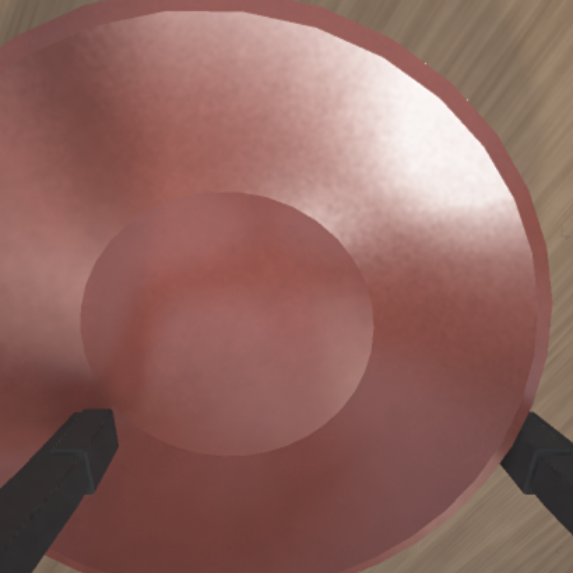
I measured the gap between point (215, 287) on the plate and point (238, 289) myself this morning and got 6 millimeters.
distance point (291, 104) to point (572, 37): 70 millimeters.
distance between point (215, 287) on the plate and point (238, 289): 6 millimeters.
